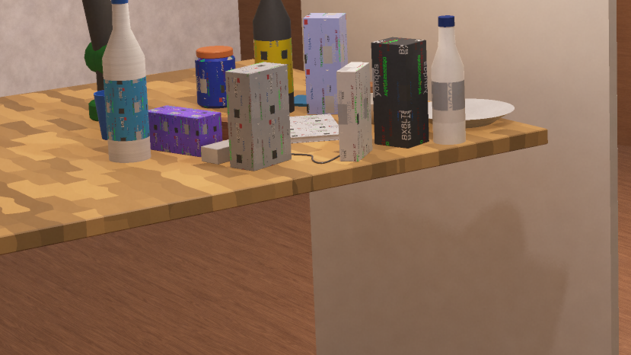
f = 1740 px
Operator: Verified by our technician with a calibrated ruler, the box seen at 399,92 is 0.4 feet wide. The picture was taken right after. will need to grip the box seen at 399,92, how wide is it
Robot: 0.4 feet
